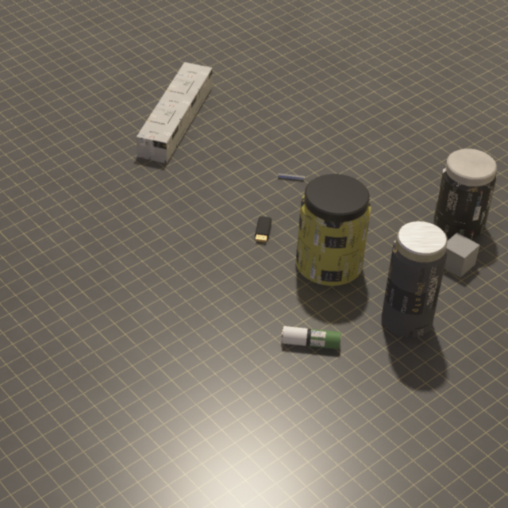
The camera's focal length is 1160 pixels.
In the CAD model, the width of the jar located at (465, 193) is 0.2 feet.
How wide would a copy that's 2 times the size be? 0.4 feet.
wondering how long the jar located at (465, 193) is About 0.3 feet.
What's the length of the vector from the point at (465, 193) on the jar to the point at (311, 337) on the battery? About 0.9 feet.
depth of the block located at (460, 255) About 4.4 feet.
